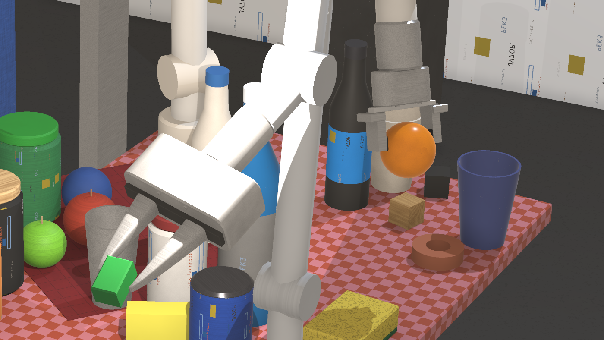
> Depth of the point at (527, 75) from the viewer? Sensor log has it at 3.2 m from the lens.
From what you told me, 3.2 m.
